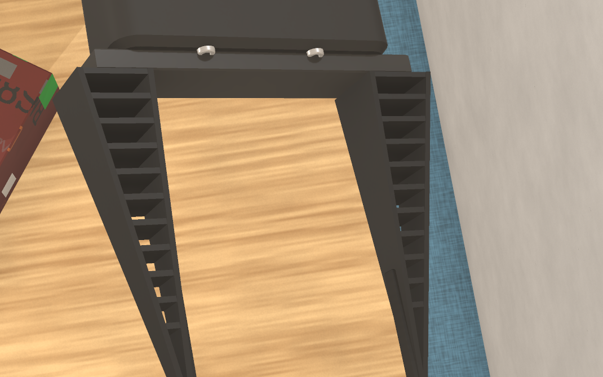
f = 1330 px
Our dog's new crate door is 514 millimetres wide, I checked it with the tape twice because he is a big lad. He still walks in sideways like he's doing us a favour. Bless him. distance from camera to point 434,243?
1361 millimetres.

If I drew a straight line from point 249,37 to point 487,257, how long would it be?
916 millimetres.

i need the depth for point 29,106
673 millimetres.

